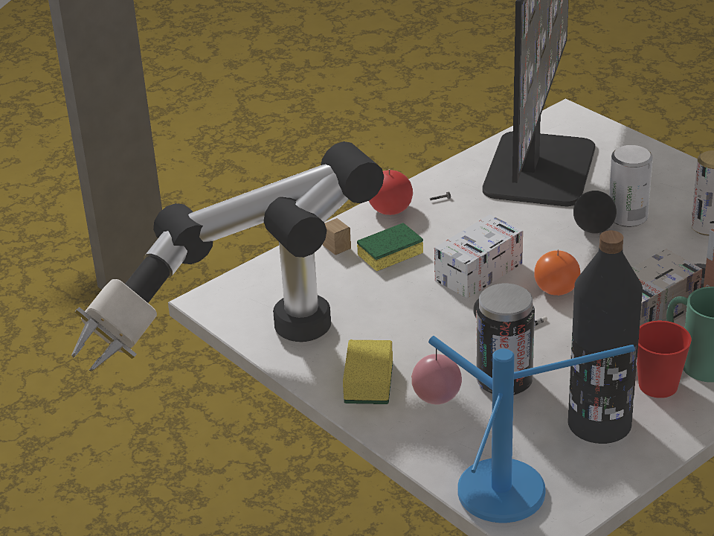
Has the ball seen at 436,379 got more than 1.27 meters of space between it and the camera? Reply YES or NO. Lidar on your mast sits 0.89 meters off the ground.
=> YES
